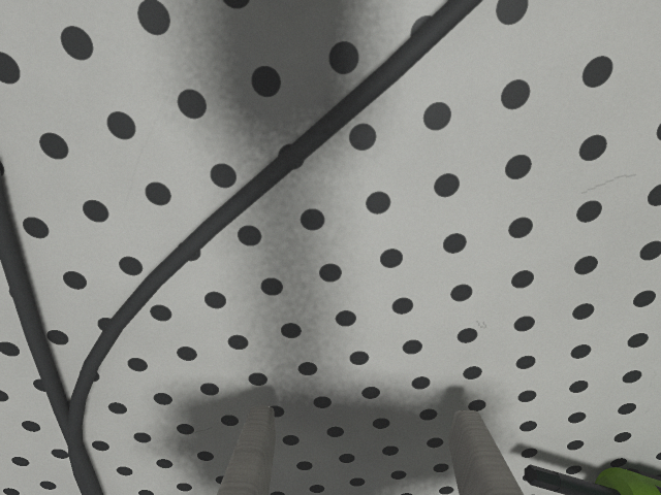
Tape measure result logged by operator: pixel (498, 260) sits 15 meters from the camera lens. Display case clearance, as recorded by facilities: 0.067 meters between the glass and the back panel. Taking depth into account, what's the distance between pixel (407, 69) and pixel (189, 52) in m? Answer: 0.042 meters
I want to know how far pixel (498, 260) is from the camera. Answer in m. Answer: That 15 meters doesn't fit this picture. I'd estimate 0.103 meters.
